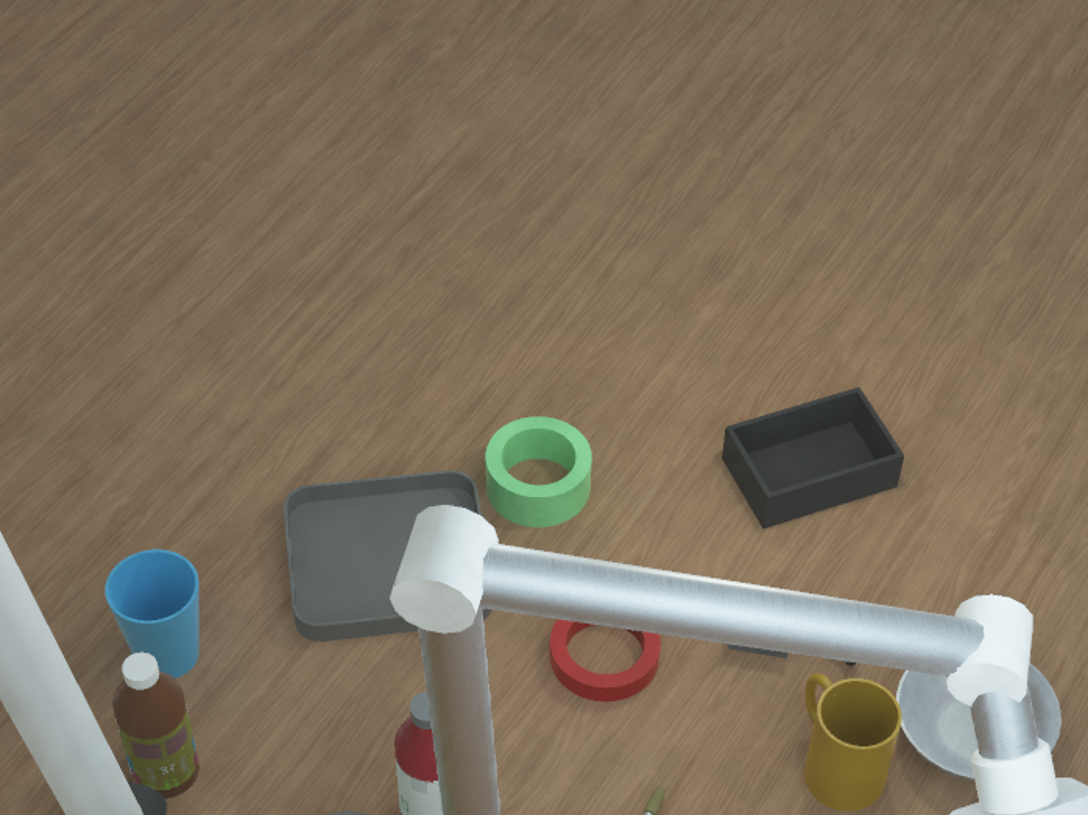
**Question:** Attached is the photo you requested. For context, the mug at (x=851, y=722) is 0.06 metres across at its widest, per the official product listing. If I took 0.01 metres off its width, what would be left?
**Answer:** 0.05 metres.

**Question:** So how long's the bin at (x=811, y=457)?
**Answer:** 0.14 metres.

